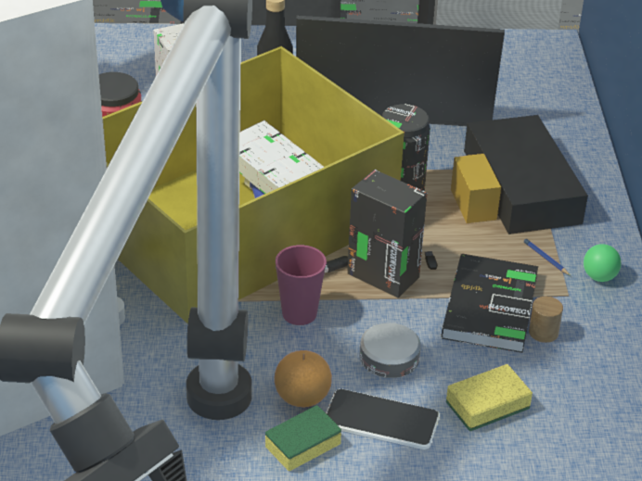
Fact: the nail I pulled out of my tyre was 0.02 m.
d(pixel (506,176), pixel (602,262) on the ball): 0.23 m
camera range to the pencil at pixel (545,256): 2.26 m
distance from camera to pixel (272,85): 2.43 m
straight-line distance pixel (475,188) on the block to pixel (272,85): 0.39 m
